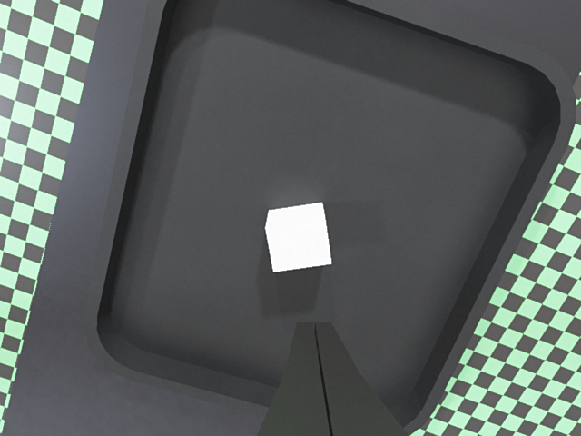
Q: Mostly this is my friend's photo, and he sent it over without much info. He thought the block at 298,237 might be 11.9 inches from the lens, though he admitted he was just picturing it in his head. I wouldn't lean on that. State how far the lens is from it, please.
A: about 9.7 inches
